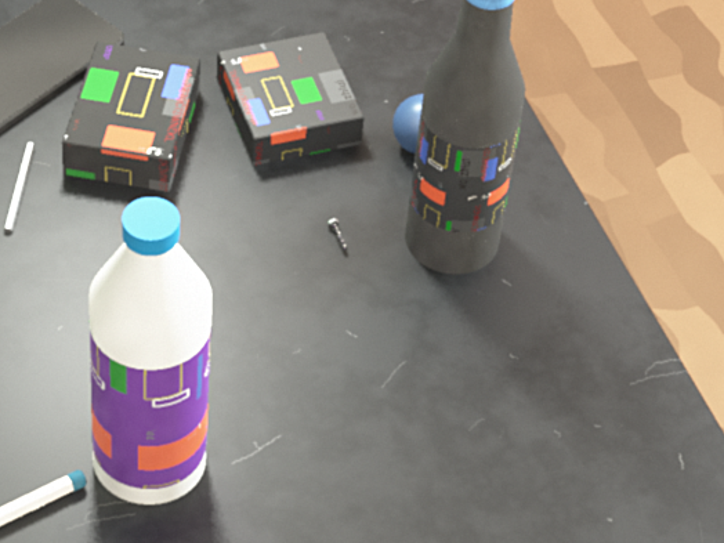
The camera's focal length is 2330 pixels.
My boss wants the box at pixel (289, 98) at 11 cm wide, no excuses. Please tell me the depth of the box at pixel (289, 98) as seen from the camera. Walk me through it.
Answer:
Actual size ~ 8.1 cm
Opposite edges: (230, 109), (348, 86)
Apparent size = sqrt((348 - 230)**2 + (109 - 86)**2) = 120 px
Depth = focal length * actual size / apparent size = 2330 * 8.1 / 120 = 157.3 cm
